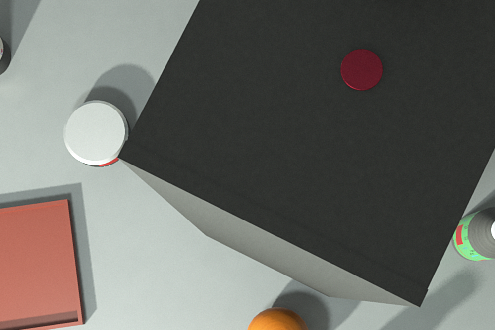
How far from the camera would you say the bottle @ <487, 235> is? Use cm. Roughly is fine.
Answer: 109
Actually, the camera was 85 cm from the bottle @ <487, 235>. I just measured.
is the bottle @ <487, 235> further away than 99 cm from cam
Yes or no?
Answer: no
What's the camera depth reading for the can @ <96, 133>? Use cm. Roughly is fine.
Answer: 94
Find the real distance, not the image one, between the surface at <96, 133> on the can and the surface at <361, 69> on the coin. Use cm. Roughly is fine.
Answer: 59
